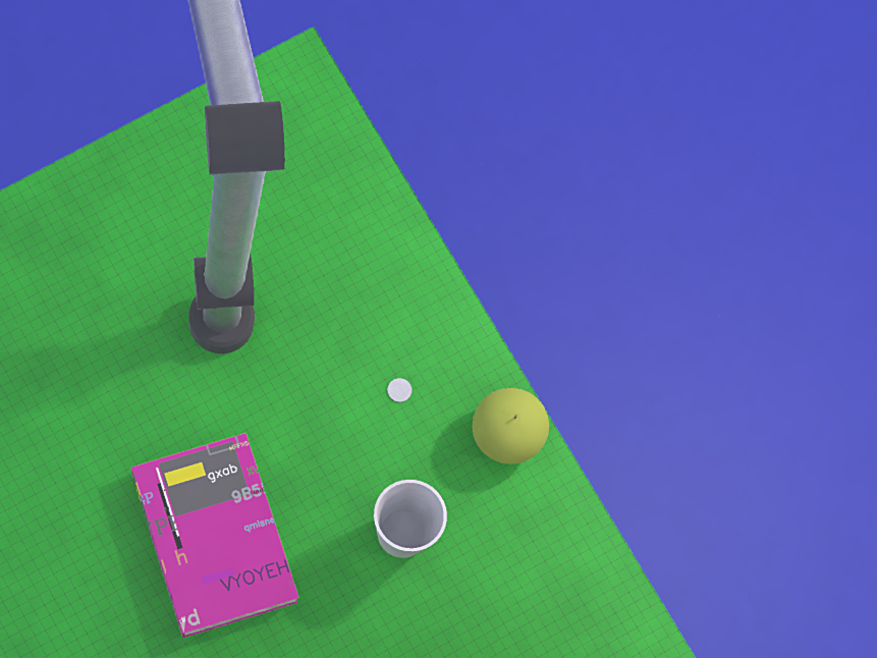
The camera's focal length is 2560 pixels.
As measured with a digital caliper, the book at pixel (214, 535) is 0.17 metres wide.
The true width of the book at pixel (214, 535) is 0.17 metres.
